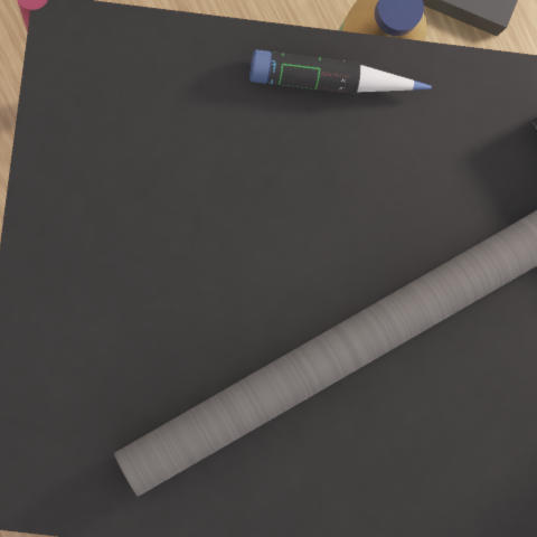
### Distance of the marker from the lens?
23.9 inches

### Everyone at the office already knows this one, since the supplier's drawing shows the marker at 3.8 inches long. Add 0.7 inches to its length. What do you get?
4.5 inches

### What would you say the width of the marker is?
0.6 inches

